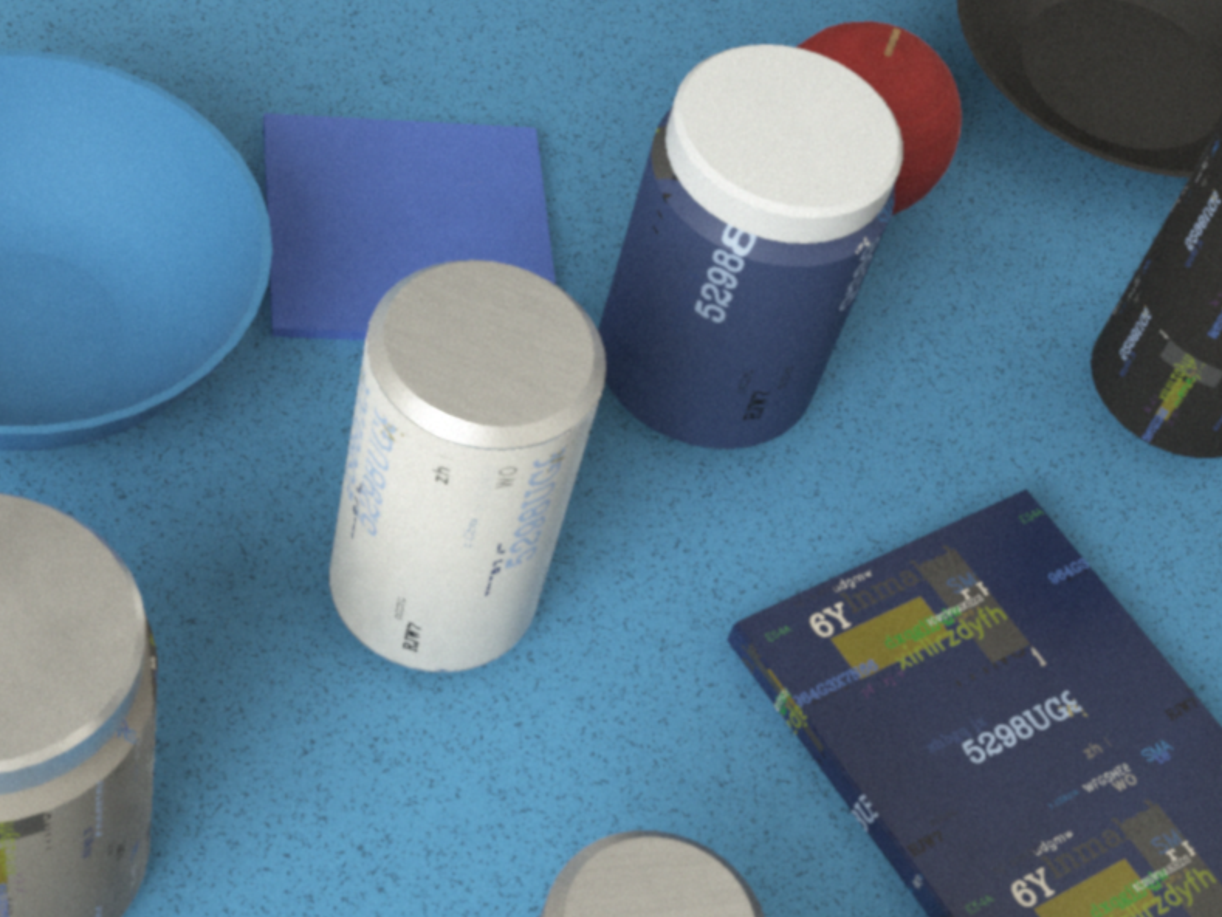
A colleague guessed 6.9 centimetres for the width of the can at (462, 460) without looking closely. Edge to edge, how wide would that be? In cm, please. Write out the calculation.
Depth ≈ 63.9 cm
Opposite edges: (350, 446), (572, 486)
Span in pixels = √((572 − 350)² + (486 − 446)²) = 226 px
Focal length ≈ 2280 px
Physical span = depth × span in pixels / focal length = 63.9 × 226 / 2280 = 6.3 cm
